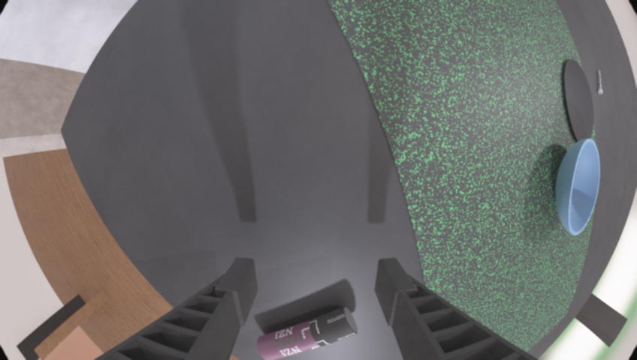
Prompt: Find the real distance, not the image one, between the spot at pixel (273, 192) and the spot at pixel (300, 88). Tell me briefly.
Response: They're about 58mm apart.

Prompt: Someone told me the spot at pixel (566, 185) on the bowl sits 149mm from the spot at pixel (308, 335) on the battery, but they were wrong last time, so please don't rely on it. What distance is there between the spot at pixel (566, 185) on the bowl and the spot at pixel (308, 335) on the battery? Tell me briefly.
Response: That's roughly 224mm.

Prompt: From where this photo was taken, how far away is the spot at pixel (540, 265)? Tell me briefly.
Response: The spot at pixel (540, 265) sits about 135mm away.

